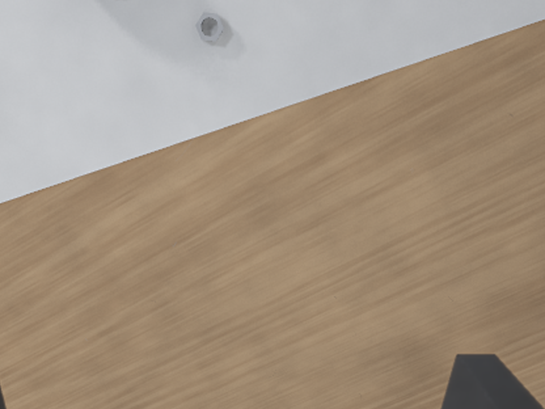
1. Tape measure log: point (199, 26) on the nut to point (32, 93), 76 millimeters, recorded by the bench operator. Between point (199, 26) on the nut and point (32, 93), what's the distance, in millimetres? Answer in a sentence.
It's 76 millimeters, as stated.
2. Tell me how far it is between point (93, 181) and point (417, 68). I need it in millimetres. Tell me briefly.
147 millimeters
